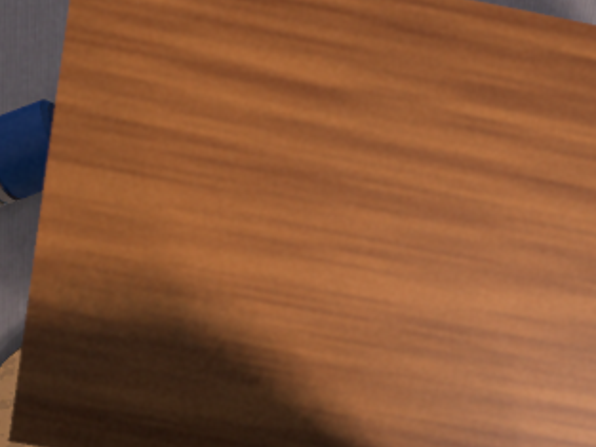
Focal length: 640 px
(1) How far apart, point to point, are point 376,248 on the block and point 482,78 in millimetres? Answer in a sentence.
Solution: The distance is about 19 mm.
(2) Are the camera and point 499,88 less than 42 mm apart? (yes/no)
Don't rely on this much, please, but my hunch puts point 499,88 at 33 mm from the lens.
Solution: no
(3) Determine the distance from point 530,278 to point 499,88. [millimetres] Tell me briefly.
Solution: Around 19 mm.
